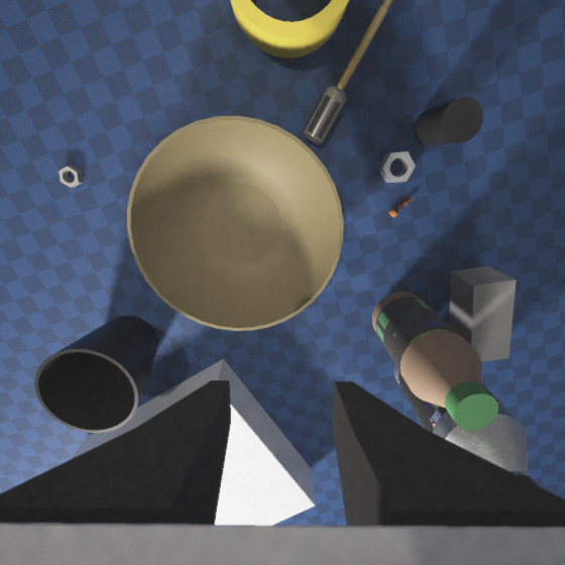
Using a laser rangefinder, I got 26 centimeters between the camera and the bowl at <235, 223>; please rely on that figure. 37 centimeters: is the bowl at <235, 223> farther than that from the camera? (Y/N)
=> N
